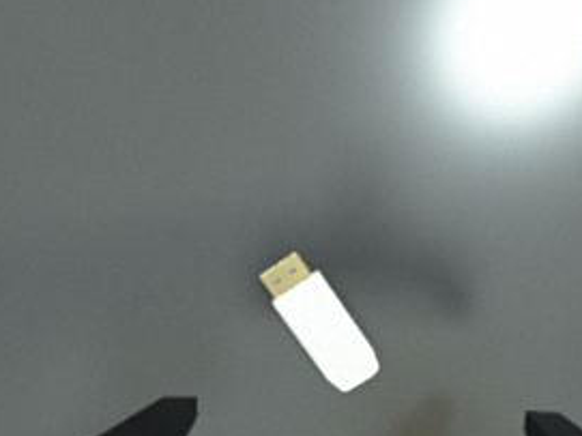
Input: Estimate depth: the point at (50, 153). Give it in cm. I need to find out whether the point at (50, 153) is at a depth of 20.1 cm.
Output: 16.8 cm.
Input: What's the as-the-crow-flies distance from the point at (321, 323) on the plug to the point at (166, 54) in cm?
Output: 9.6 cm.
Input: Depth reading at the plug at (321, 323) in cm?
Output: 14.9 cm.
